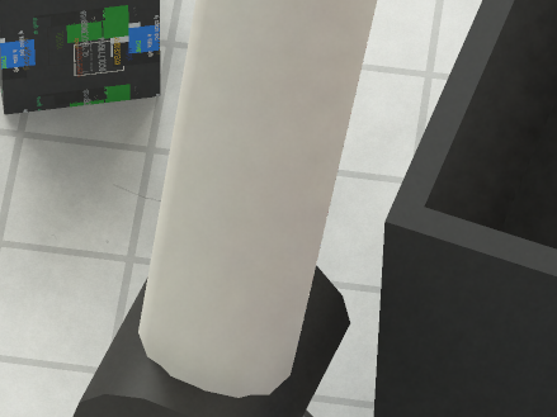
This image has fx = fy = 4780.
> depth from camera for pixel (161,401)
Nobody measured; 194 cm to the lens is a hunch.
167 cm.
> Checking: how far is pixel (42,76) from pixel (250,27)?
42 cm.
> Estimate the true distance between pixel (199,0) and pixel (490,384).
29 cm.
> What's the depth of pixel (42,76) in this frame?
189 cm.
